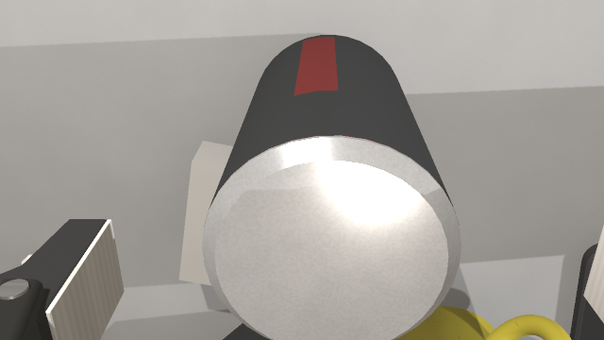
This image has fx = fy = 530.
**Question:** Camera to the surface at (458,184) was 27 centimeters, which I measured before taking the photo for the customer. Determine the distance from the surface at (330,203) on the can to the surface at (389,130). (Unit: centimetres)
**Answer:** 2.6 centimeters.

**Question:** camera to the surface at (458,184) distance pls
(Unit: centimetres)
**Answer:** 27 centimeters.

